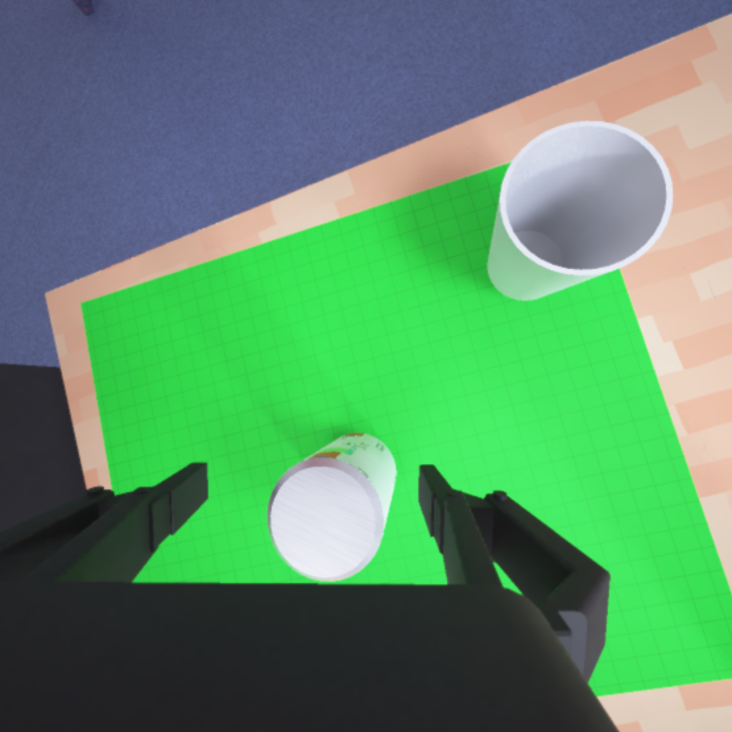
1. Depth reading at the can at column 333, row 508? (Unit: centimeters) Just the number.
18.5
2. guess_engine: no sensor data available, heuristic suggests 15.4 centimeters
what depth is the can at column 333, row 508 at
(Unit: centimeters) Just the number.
18.5
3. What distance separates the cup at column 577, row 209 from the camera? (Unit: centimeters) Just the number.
25.3
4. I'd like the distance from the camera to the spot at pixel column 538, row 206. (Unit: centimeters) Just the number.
26.5
